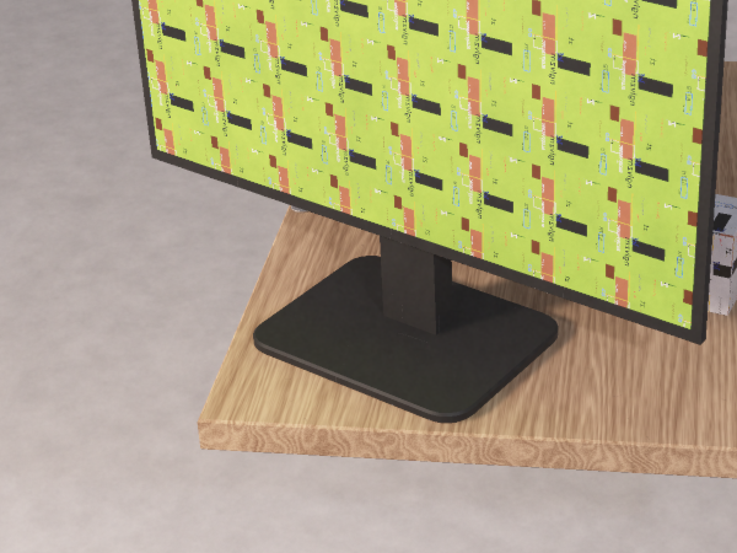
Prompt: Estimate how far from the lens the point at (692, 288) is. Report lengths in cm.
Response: 117.3 centimeters

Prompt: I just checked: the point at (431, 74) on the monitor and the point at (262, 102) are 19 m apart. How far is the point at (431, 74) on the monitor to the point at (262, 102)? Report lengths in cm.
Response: I think there's been a mix-up: it looks like 18.8 centimeters, not 19 m.

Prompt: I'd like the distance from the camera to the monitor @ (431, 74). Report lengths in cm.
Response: 123.5 centimeters

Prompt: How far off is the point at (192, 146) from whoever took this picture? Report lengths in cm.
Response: 144.6 centimeters

